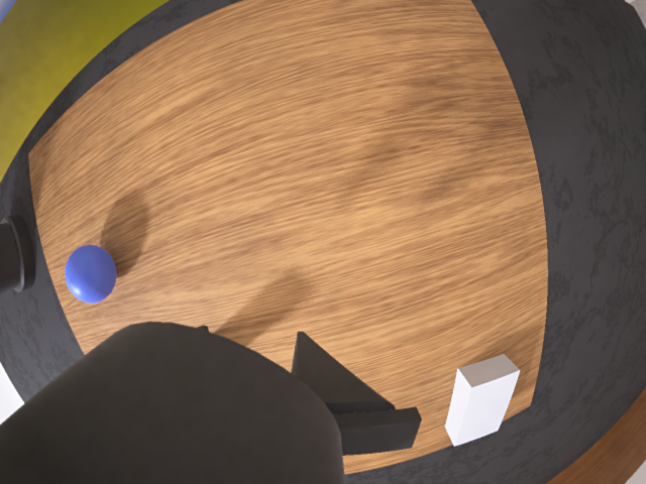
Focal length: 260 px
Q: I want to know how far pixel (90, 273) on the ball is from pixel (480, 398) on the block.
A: Measured point to point, pixel (90, 273) on the ball and pixel (480, 398) on the block are 29cm apart.
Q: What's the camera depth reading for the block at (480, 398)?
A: The range from the camera to the block at (480, 398) is 14.6cm.
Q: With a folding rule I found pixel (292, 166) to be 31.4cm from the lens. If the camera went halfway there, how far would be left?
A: It works out to 15.7cm.
